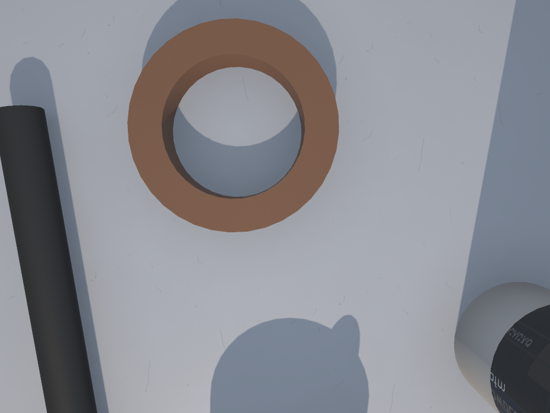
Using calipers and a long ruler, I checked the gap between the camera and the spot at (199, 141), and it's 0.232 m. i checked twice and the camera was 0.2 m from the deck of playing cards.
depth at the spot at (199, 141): 0.232 m.
